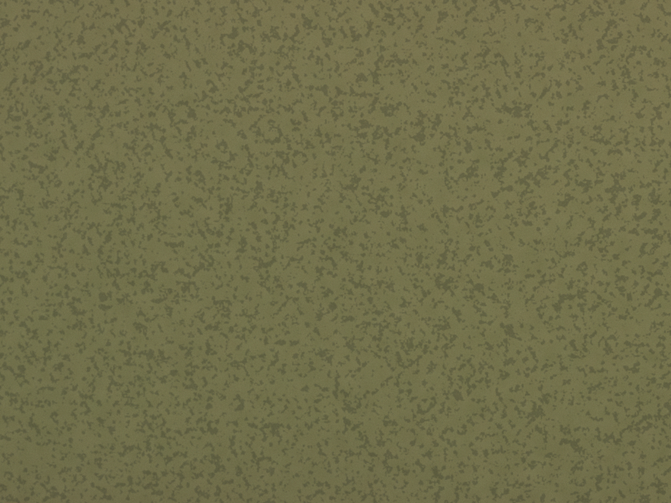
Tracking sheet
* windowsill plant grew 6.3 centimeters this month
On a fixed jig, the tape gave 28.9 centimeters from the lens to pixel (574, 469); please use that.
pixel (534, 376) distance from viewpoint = 28.9 centimeters
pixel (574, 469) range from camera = 28.9 centimeters
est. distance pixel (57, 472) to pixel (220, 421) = 2.7 centimeters
